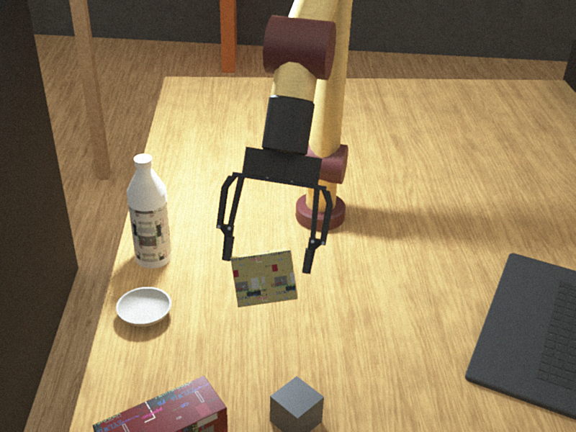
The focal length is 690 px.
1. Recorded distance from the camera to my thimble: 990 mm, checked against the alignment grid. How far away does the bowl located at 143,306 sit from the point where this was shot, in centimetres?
120.4 cm
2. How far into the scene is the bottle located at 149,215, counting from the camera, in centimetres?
122.8 cm
